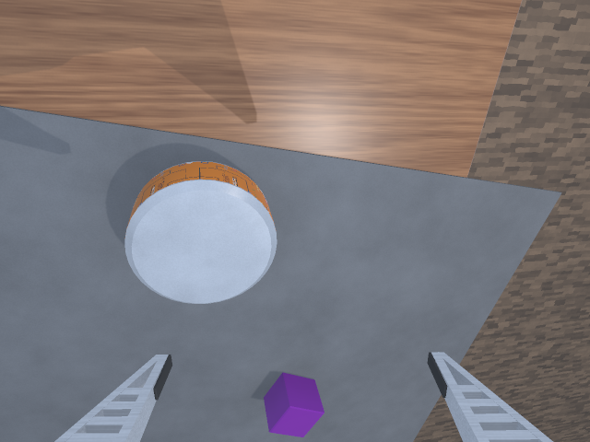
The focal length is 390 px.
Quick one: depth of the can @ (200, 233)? Approximately 0.215 m
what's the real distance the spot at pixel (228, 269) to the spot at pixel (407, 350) Approximately 0.215 m
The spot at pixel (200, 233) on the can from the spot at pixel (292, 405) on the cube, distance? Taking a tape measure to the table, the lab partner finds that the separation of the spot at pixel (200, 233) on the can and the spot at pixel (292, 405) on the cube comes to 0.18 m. 0.18 m
